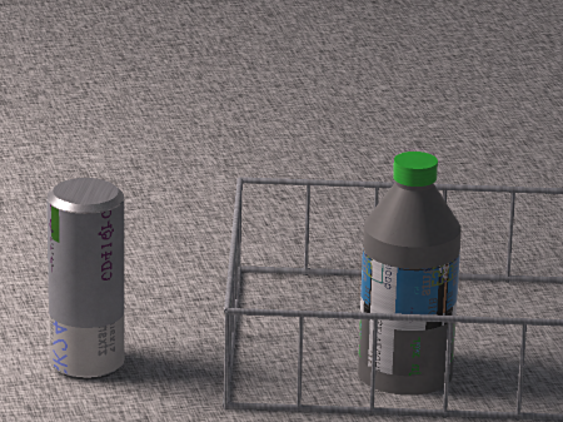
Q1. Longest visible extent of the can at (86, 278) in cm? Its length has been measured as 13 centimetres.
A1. 13 centimetres

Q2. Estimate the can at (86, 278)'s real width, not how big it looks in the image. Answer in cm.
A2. 5 centimetres

